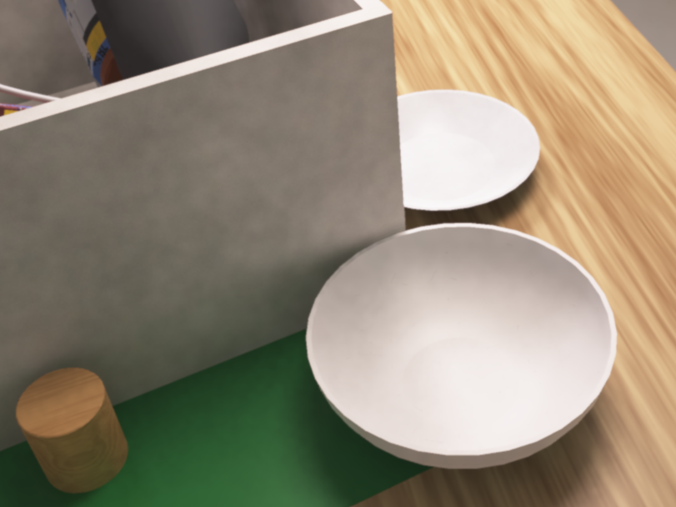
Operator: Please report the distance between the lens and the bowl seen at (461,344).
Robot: 63 cm.
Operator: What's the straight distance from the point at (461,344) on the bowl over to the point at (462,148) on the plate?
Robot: 22 cm.
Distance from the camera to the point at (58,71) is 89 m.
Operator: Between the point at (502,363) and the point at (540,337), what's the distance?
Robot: 3 cm.
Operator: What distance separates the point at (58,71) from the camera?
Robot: I think there's been a mix-up: it looks like 89 cm, not 89 m.
